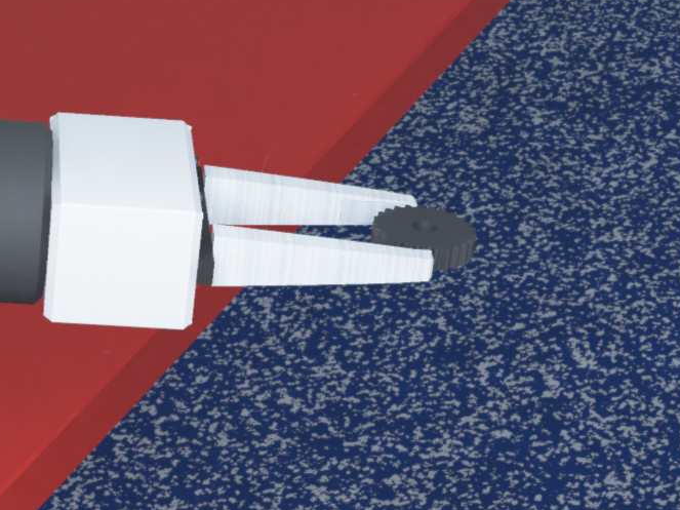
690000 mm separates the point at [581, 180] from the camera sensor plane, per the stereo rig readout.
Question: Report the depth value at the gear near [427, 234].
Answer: ~1103 mm

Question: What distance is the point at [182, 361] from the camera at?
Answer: ~2740 mm

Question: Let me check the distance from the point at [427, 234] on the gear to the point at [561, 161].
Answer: ~1926 mm

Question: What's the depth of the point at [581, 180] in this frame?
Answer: It looks closer to 2980 mm, so I'd double-check that 690000 mm.

